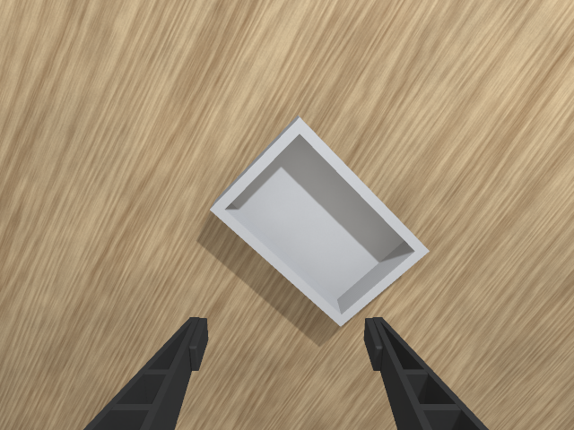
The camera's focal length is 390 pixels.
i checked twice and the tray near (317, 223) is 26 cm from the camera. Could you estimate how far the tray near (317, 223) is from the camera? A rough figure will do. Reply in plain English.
26 cm from the camera.
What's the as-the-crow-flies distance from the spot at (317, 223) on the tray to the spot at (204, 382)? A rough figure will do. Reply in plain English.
Straight line: 15 cm.
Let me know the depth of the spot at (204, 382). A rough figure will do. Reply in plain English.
30 cm from the camera.
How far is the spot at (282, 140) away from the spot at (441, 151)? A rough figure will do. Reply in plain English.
Straight line: 10 cm.
